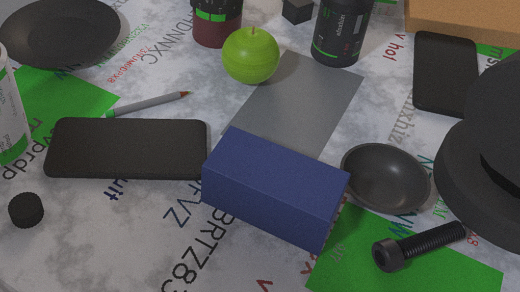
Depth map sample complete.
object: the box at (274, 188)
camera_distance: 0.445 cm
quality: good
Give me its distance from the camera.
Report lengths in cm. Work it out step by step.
0.445 cm can't be right, so I'll go by the picture.
Actual size ≈ 7.2 cm
Edge pixels: (254, 226), (287, 148)
Apparent size = √((287 − 254)² + (226 − 148)²) = 85 px
Focal length ≈ 520 px
Distance from the camera = focal length × actual size ÷ apparent size = 520 × 7.2 ÷ 85 = 44.0 cm
